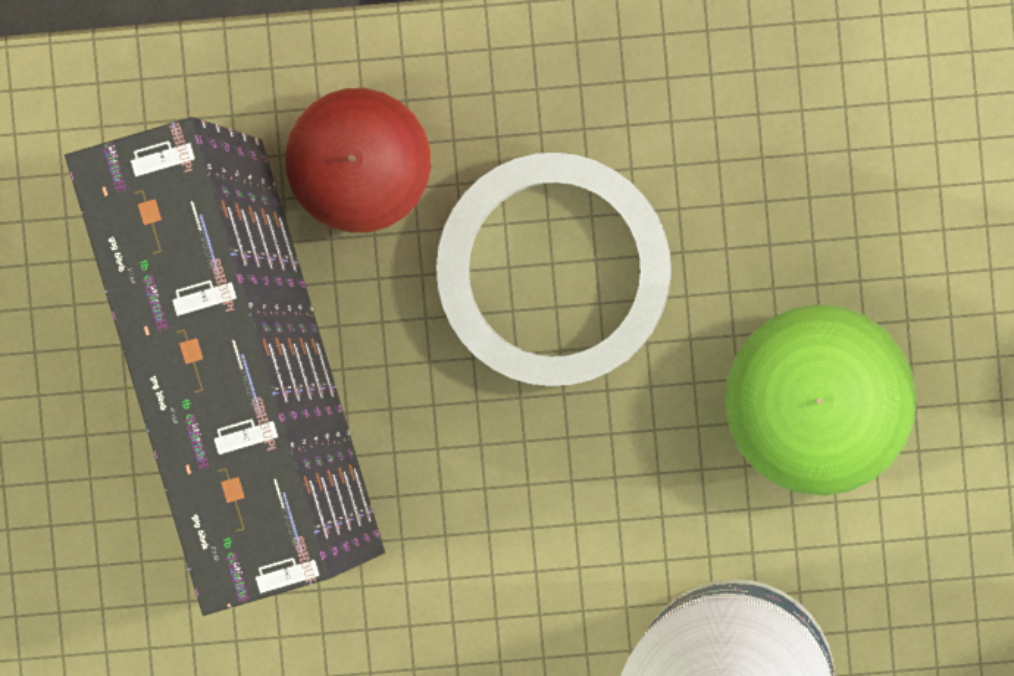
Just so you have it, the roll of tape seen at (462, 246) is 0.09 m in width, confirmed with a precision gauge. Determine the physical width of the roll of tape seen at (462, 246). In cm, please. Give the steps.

Real size ≈ 9.0 cm (given)
So the width is 9.0 cm.
